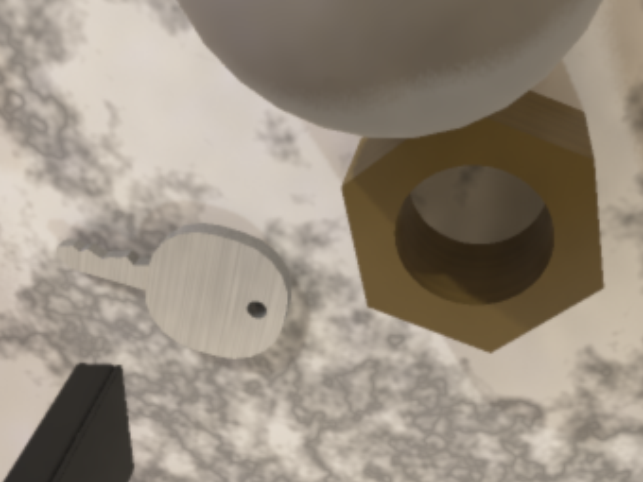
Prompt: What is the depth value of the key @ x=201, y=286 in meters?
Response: 0.17 m

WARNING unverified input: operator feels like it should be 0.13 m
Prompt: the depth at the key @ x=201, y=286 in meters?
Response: 0.17 m

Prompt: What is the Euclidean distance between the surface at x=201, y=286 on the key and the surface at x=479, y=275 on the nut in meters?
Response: 0.05 m

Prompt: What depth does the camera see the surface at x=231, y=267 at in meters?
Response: 0.16 m

